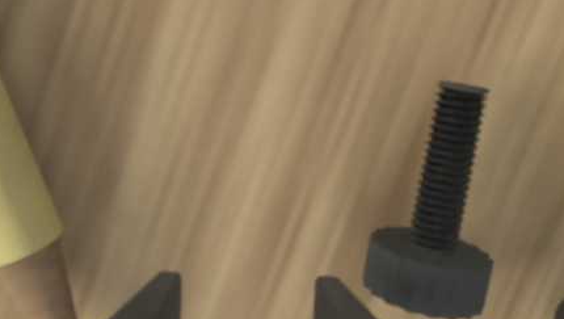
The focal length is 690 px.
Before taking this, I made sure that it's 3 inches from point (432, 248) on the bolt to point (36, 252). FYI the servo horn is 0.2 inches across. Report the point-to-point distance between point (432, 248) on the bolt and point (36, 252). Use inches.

3

